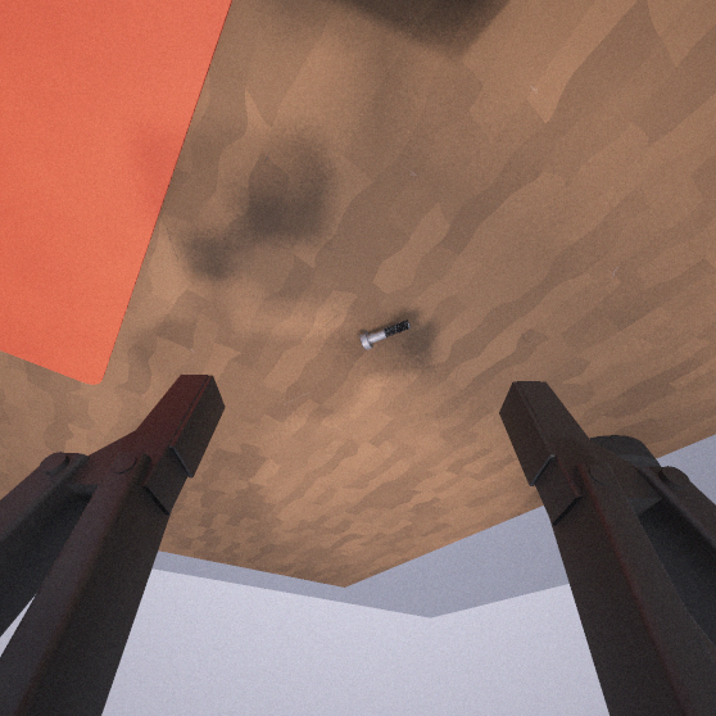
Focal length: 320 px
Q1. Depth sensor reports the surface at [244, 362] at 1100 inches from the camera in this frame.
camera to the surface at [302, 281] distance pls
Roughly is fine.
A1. 7 inches

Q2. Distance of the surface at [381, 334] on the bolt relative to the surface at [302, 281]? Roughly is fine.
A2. 2 inches

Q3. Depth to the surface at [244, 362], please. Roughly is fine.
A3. I think there's been a mix-up: it looks like 8 inches, not 1100 inches.

